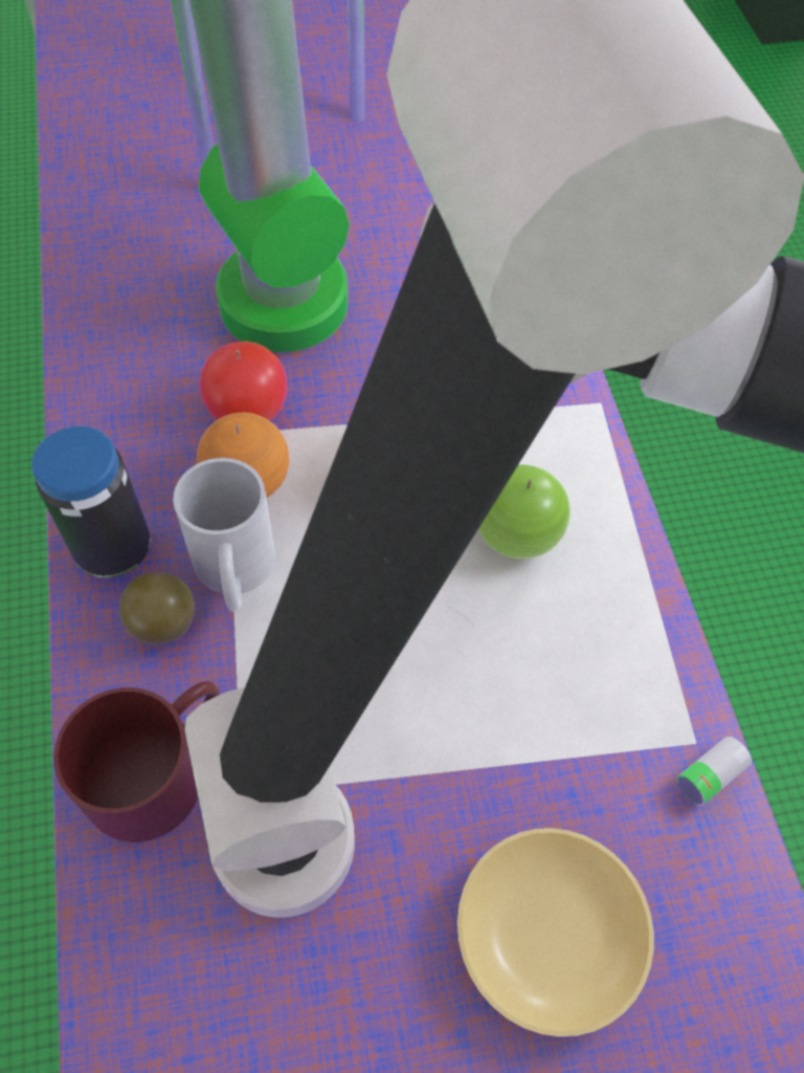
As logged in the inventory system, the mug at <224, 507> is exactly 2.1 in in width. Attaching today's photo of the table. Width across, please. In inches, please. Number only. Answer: 2.1
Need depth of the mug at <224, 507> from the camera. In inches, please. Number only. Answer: 26.7
